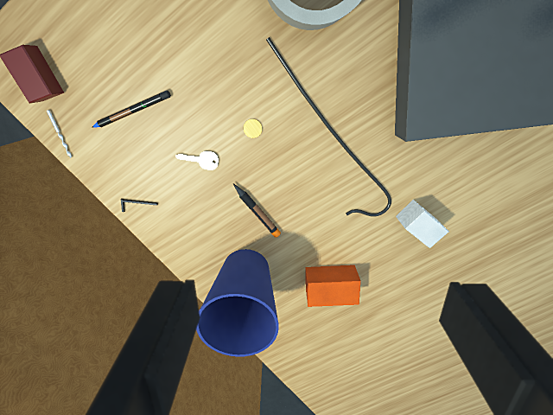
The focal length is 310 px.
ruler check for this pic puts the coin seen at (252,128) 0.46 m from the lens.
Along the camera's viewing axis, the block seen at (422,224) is 0.48 m out.
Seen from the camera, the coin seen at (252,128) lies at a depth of 0.46 m.
